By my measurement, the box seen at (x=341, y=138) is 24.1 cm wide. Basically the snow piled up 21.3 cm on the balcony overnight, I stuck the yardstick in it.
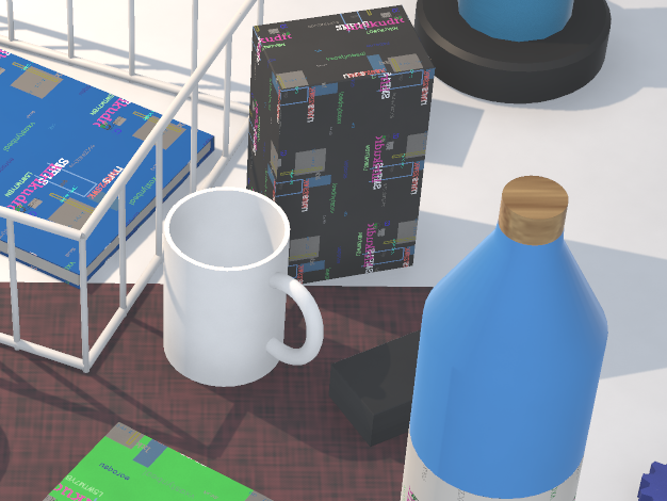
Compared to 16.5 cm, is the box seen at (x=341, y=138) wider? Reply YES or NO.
YES
